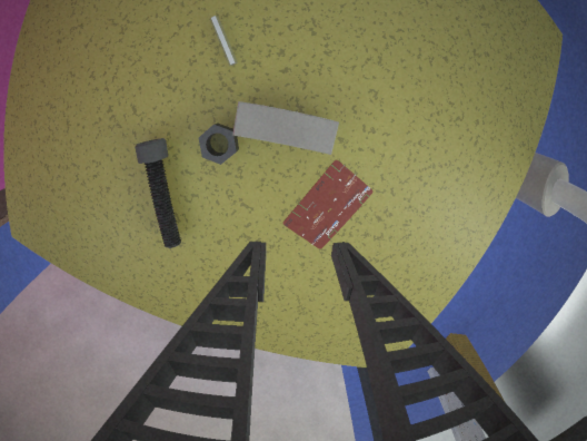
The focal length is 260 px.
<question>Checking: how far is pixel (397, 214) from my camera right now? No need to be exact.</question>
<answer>Somewhere near 0.27 m.</answer>
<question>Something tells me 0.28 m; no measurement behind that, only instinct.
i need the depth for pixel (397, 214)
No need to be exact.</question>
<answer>It's 0.27 m away.</answer>
